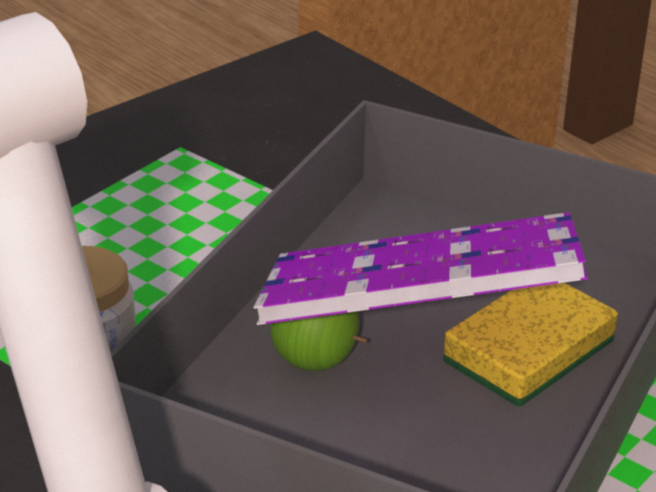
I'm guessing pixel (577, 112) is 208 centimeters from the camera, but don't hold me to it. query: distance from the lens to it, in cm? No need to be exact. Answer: 273
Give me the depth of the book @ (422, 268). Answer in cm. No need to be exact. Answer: 97
